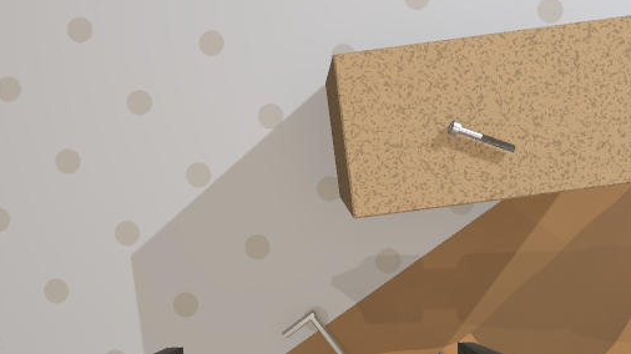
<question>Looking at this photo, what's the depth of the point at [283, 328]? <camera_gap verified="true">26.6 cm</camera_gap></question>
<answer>26.6 cm.</answer>
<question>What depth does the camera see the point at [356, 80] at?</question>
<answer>~17.6 cm.</answer>
